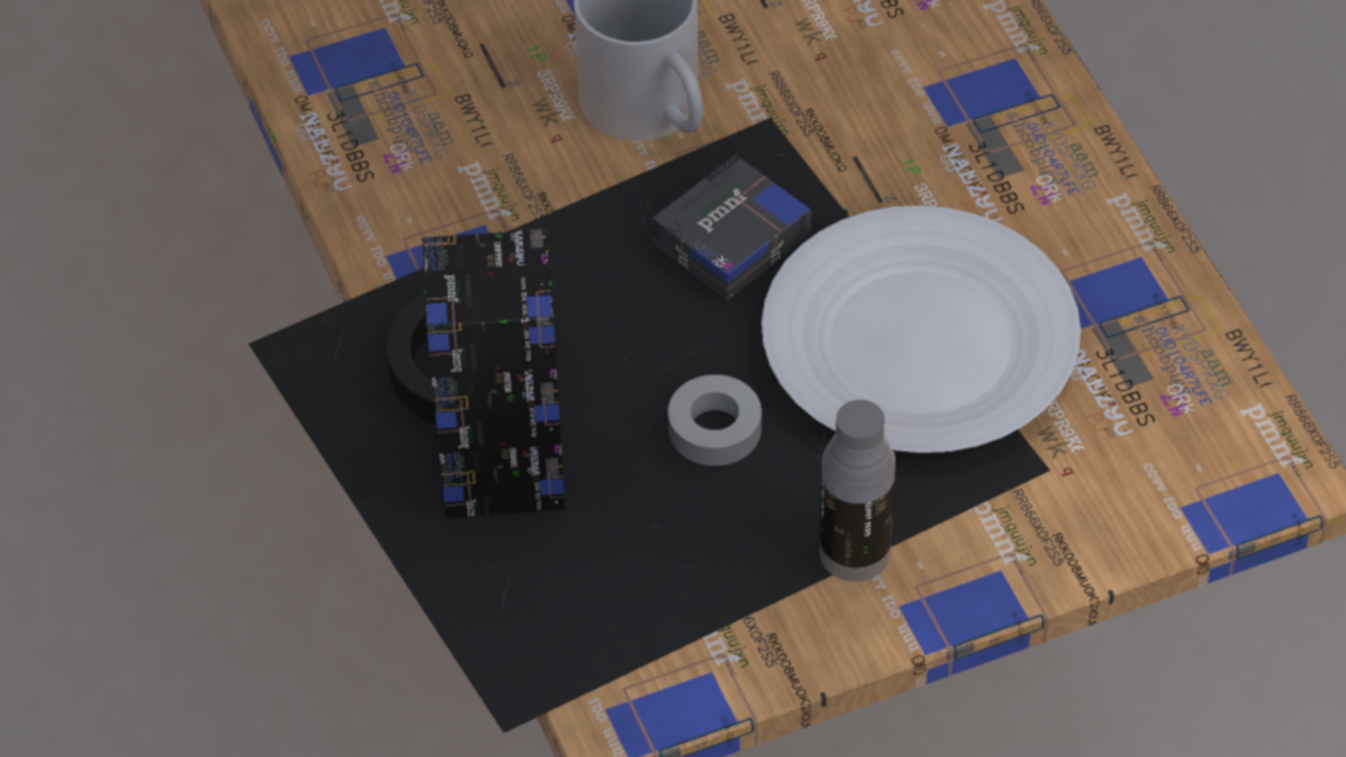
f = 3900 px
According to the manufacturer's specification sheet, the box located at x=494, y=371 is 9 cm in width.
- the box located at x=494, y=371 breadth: 9 cm
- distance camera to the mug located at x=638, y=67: 317 cm
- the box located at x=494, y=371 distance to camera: 287 cm
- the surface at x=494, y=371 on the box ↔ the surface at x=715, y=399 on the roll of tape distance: 25 cm
